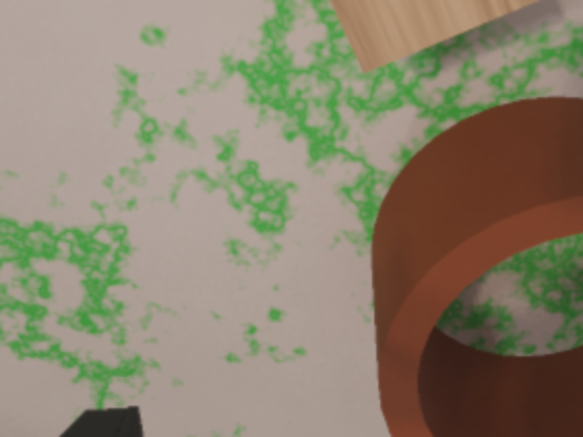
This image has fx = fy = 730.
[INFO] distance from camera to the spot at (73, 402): 241 millimeters
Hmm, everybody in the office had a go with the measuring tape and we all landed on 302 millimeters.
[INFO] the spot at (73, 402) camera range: 302 millimeters
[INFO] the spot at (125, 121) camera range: 236 millimeters
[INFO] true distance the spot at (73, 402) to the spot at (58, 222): 82 millimeters
